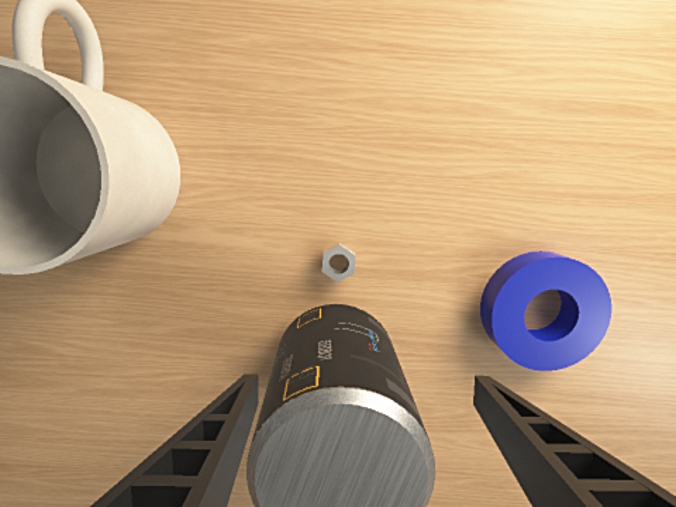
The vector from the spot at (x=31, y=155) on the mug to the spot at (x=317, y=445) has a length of 0.222m.
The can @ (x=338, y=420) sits 0.152m from the camera.
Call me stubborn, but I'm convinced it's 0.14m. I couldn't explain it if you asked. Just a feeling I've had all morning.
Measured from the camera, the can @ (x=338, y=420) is 0.152m away.
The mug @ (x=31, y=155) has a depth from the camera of 0.229m.
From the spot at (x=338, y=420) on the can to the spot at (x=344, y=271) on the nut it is 0.108m.
